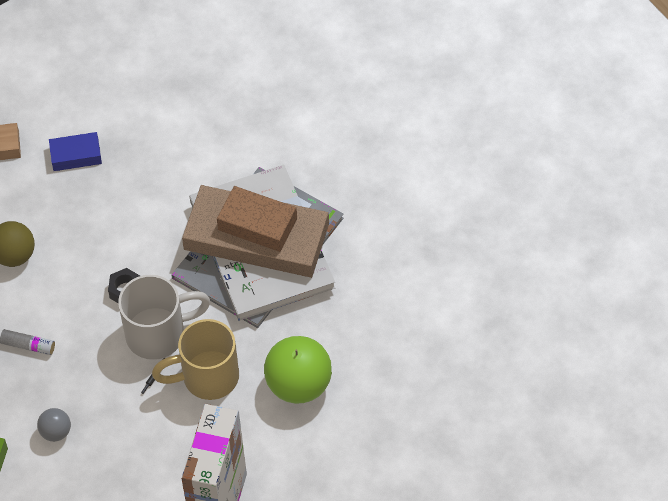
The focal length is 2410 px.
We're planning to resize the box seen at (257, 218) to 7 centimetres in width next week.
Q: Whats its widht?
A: 6 centimetres
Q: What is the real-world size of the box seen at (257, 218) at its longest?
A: 9 centimetres
